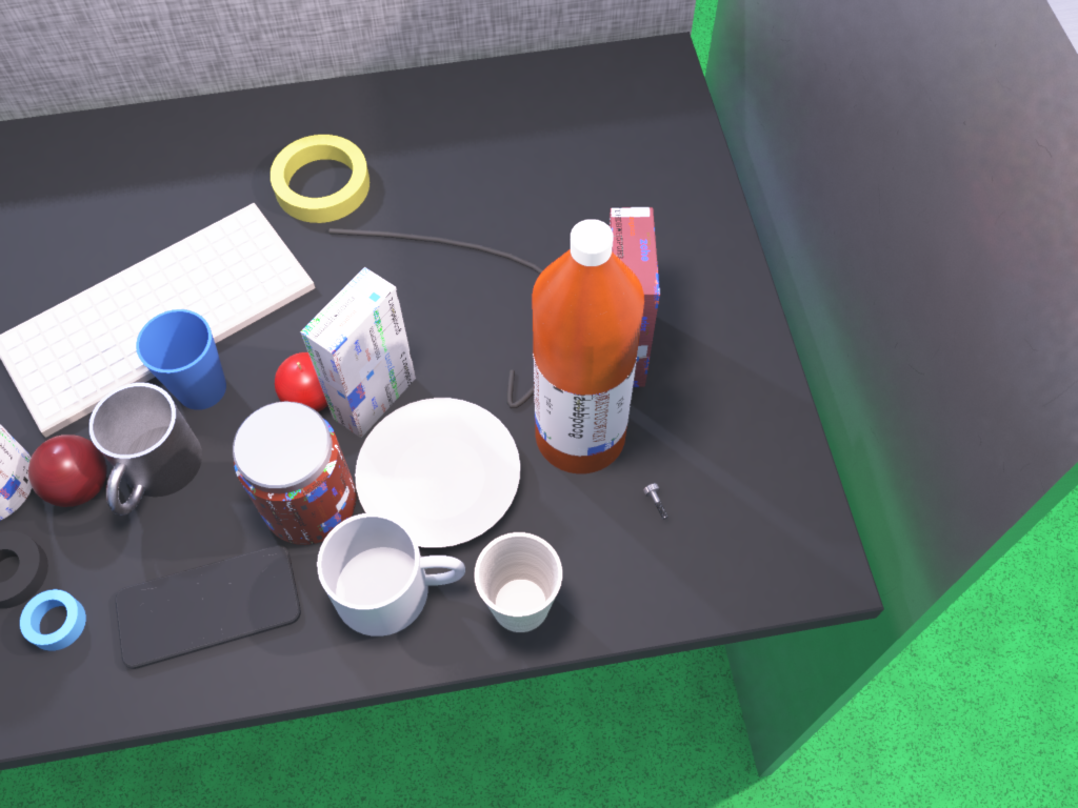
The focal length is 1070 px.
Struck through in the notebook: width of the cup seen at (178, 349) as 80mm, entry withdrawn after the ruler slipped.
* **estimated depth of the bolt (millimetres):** 998
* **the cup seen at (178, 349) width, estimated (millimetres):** 98
